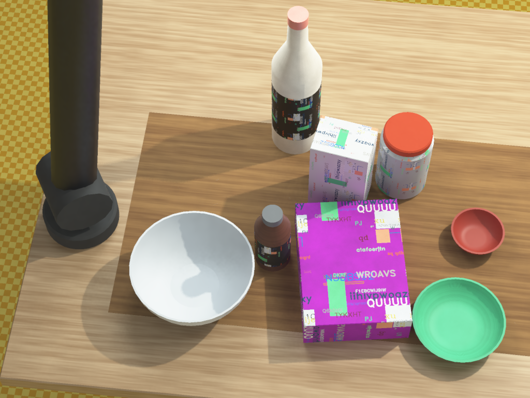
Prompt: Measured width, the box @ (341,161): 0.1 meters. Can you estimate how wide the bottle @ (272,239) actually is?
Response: 0.05 meters

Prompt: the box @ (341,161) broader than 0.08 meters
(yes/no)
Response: yes

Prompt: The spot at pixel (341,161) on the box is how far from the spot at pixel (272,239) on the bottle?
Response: I get 0.16 meters.

